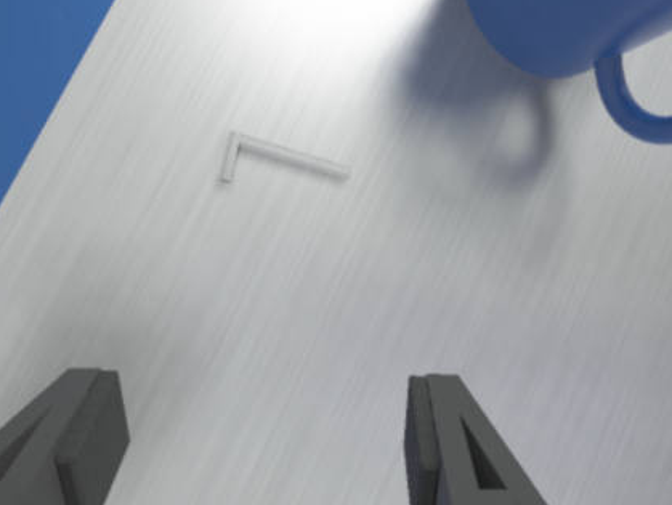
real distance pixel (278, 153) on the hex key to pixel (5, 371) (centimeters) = 10.9
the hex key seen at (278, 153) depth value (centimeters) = 23.1
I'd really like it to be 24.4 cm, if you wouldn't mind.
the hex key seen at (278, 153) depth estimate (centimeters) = 23.1
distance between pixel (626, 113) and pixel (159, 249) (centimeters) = 16.9
